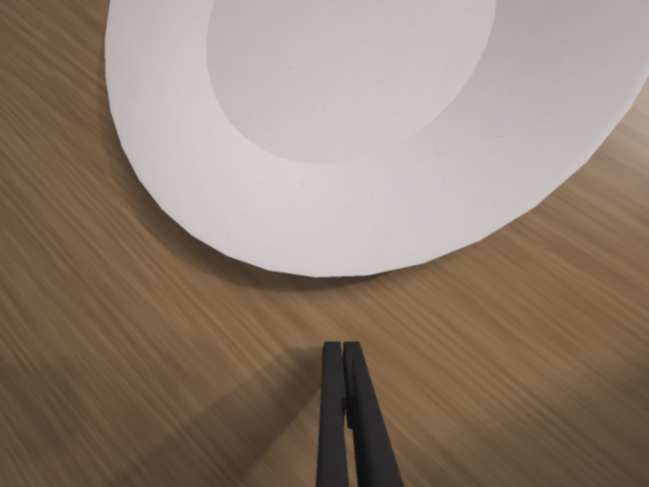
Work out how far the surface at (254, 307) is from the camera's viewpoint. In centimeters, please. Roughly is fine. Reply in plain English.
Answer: Seen from the camera, the surface at (254, 307) lies at a depth of 15 centimeters.
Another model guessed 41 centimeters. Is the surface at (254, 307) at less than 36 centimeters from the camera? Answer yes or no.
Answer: yes
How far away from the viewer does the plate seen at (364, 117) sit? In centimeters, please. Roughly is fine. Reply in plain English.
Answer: The depth of the plate seen at (364, 117) is 13 centimeters.
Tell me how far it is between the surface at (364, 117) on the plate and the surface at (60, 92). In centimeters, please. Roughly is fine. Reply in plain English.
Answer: Measured point to point, the surface at (364, 117) on the plate and the surface at (60, 92) are 20 centimeters apart.
